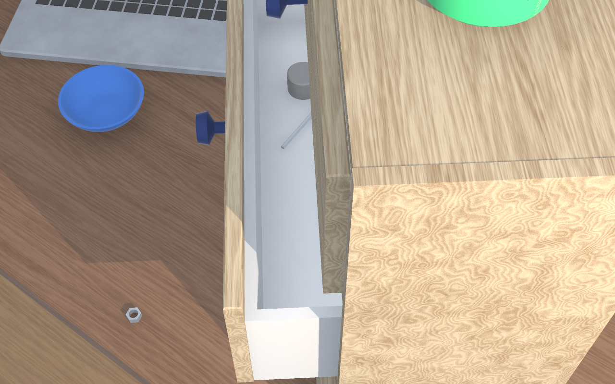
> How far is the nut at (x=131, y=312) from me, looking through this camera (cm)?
approx. 79 centimetres
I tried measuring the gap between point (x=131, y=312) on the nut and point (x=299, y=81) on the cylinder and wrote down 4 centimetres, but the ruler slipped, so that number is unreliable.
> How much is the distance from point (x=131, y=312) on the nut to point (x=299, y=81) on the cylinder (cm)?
approx. 28 centimetres
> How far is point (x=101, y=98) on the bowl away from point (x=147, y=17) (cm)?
approx. 13 centimetres
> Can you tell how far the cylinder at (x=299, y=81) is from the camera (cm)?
approx. 74 centimetres
